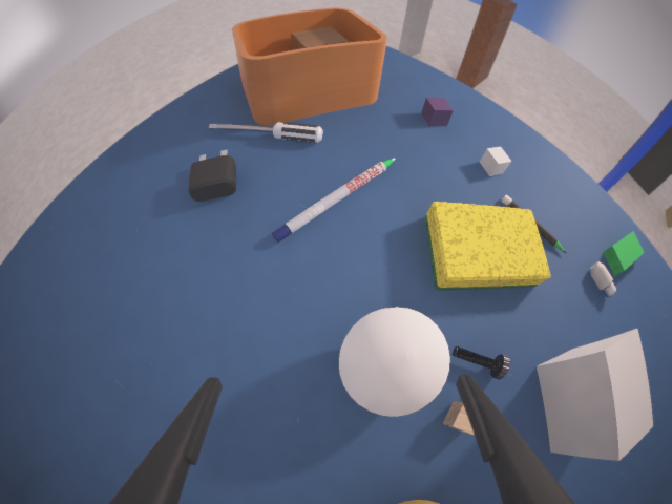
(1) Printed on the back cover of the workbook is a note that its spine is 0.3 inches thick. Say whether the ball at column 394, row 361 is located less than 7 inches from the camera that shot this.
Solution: yes
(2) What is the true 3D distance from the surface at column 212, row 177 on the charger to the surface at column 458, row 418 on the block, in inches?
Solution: 10.4 inches
